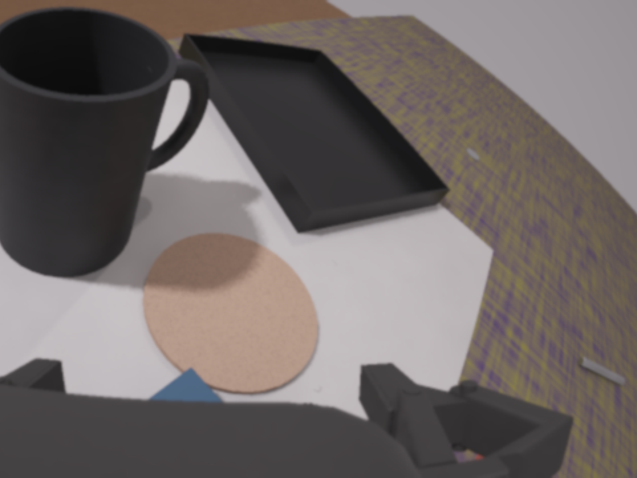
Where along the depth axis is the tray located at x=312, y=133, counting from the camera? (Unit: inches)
13.2
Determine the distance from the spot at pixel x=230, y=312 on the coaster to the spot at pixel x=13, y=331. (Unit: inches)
3.8
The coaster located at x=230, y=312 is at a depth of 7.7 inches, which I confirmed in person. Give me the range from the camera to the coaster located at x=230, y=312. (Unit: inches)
7.7
